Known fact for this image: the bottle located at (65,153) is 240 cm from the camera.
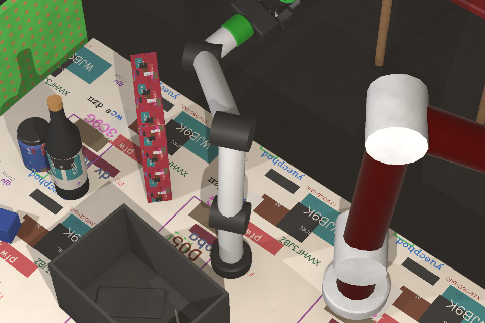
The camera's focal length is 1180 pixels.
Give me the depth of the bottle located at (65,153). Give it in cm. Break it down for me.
Distance from the camera ≈ 240.0 cm (given)
So the depth is 240.0 cm.
